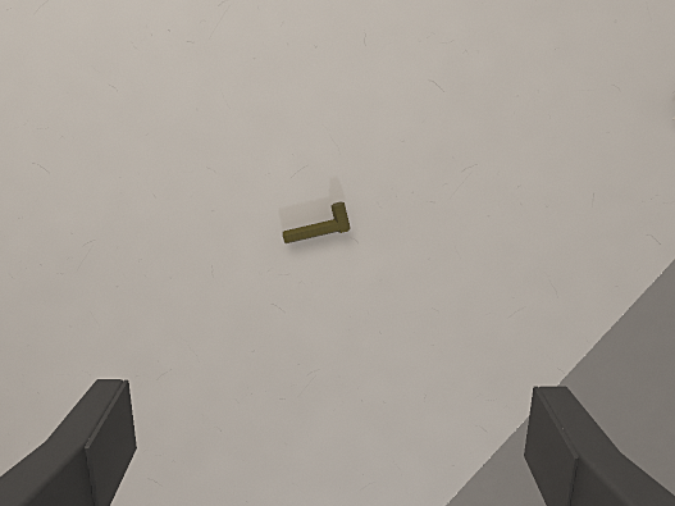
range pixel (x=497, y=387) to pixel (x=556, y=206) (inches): 5.9
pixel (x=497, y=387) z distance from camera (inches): 18.4
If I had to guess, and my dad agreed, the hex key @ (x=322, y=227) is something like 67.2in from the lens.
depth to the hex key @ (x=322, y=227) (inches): 16
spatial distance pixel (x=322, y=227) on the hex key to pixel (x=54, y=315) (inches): 8.4
